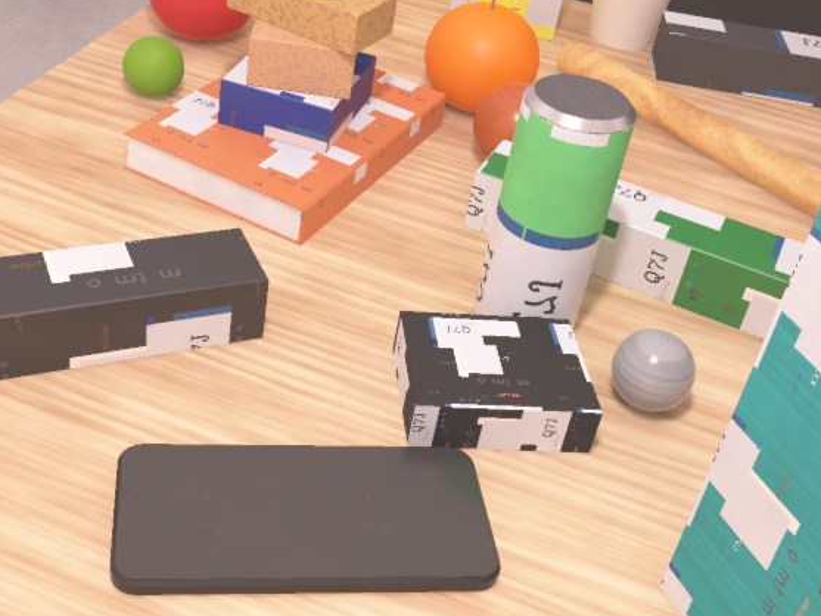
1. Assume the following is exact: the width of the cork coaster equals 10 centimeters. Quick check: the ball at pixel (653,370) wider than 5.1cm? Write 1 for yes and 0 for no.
0
